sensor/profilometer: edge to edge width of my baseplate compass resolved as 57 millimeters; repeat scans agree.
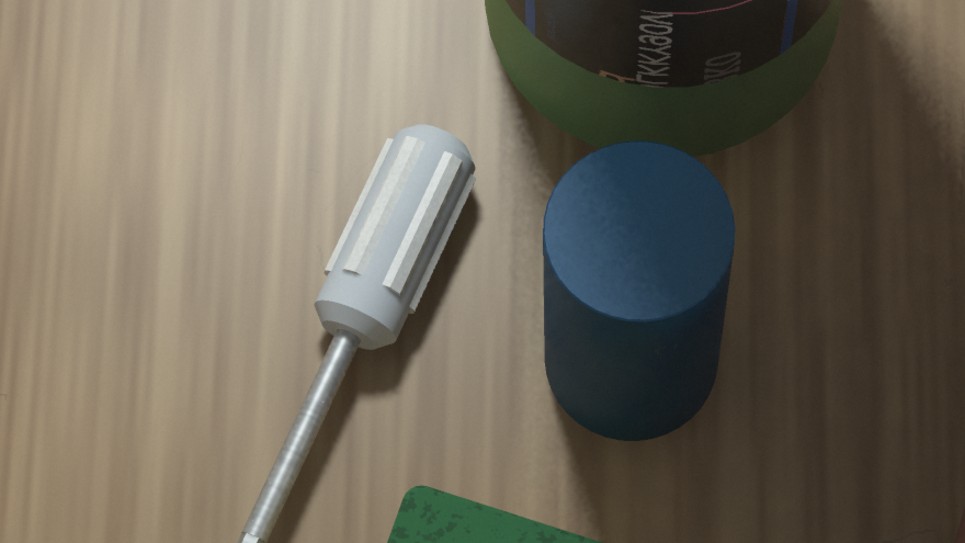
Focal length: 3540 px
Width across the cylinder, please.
Approximately 34 millimeters
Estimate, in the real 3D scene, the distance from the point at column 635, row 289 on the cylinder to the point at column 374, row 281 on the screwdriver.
Approximately 81 millimeters
